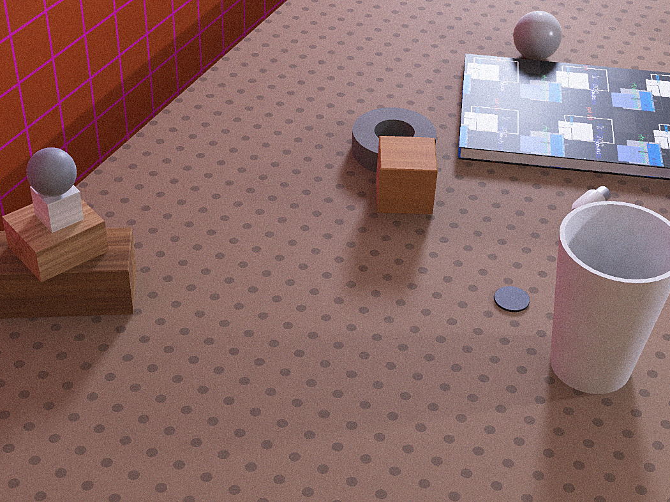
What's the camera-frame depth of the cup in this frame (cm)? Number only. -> 66.6
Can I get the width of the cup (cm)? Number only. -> 6.5
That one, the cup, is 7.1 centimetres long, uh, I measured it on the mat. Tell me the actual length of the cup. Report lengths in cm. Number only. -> 7.1
